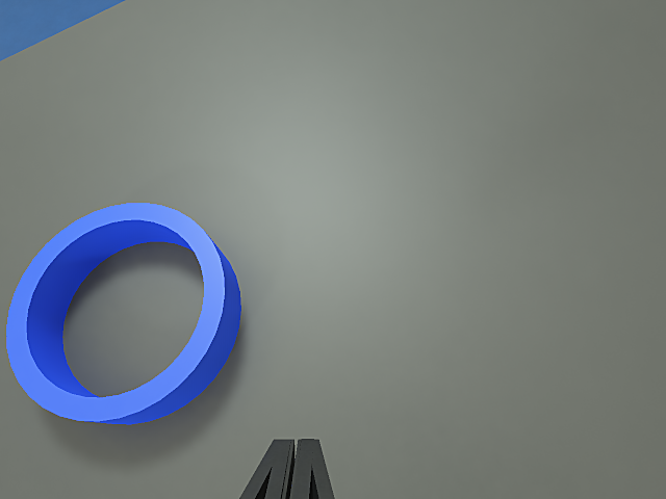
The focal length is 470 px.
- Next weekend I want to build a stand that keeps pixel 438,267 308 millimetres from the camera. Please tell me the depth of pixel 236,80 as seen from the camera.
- 268 millimetres.
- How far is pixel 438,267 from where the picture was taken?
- 213 millimetres.
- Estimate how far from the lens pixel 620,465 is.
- 176 millimetres.
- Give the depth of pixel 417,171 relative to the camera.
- 233 millimetres.
